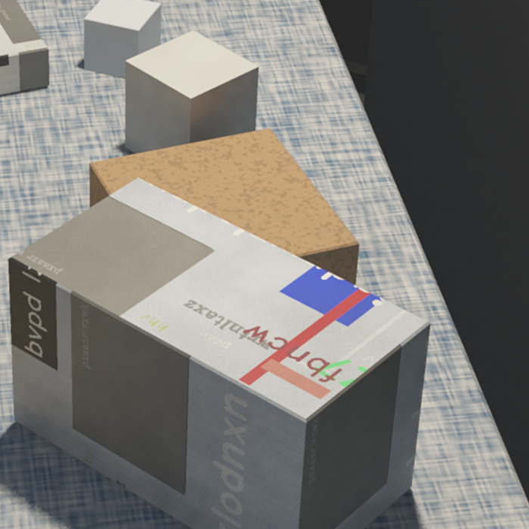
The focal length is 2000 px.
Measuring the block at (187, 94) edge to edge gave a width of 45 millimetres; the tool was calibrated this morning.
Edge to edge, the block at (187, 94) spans 45 millimetres.
